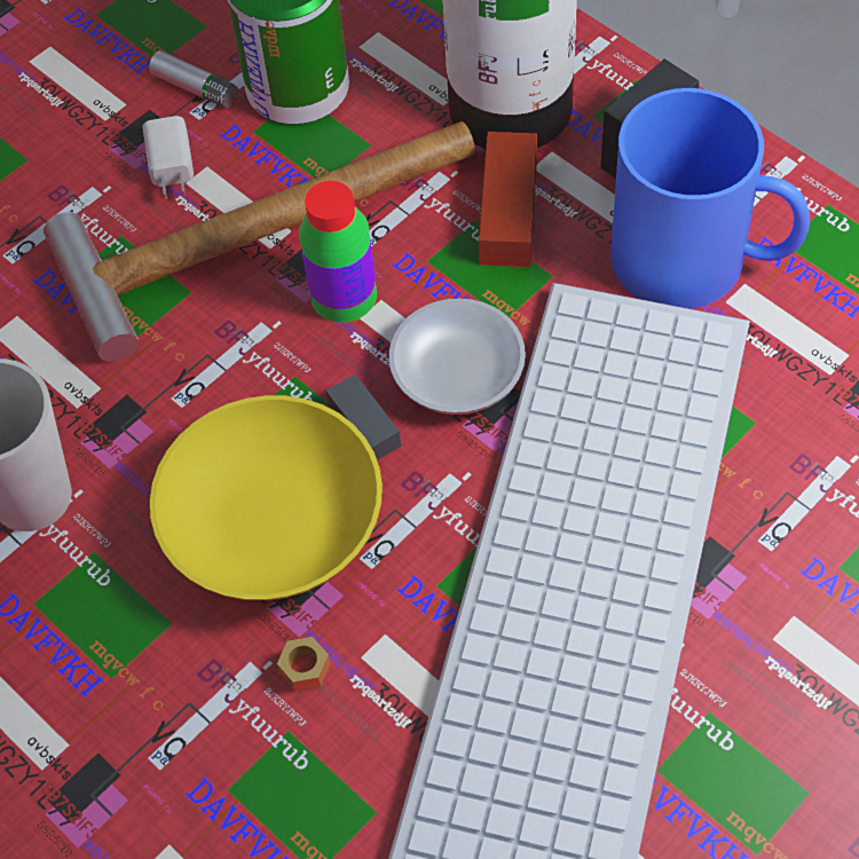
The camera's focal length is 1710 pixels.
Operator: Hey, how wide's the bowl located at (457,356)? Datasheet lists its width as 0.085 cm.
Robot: That 0.085 cm doesn't fit this picture. I'd estimate 0.085 m.
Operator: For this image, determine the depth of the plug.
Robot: Close to 1.17 m.
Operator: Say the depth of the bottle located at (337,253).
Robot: 1.061 m or so.
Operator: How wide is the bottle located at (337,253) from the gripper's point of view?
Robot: Maybe 0.042 m.
